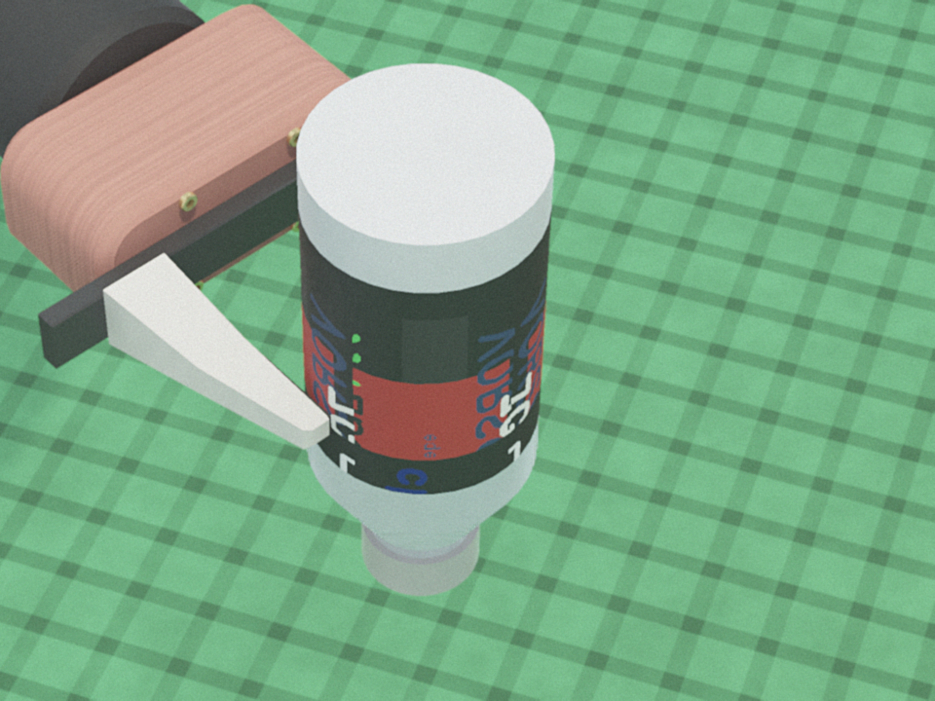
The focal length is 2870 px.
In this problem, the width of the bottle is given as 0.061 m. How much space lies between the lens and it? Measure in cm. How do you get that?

Real span = 6.1 cm (given)
Edge pixels: (302, 330), (543, 330)
Apparent span = 543 - 302 = 241 px
Depth = focal length * real span / apparent span = 2870 * 6.1 / 241 = 72.6 cm
